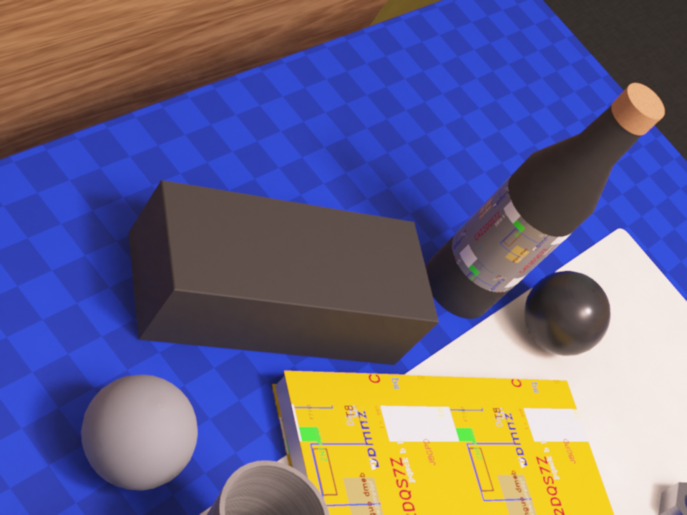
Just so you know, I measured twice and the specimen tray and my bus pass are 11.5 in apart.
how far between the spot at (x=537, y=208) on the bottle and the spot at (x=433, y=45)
12.7 in.

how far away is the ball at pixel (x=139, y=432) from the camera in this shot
26.7 in.

